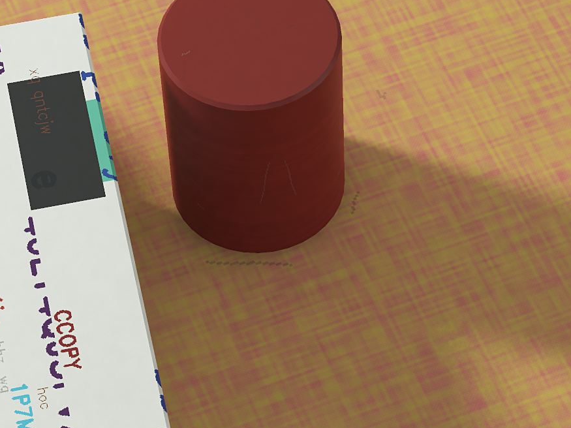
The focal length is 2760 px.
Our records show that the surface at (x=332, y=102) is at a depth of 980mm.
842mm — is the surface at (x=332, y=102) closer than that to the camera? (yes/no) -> no
